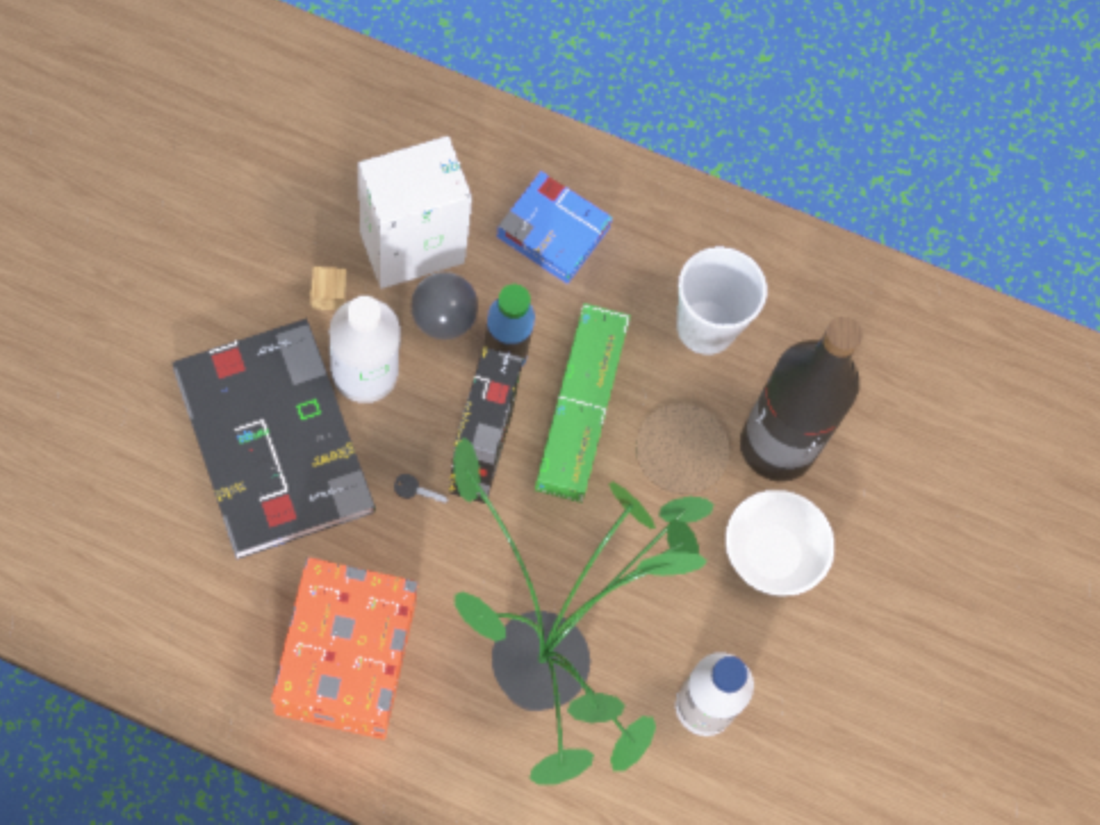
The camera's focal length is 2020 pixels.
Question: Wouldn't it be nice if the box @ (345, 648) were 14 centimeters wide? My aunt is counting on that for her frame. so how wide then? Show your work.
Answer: Depth: about 180.3 cm
Edges: (288, 634), (401, 660)
Size in the image = sqrt((401 - 288)^2 + (660 - 634)^2) = 116 px
Actual size = depth * size in the image / focal length = 180.3 * 116 / 2020 = 10.4 cm
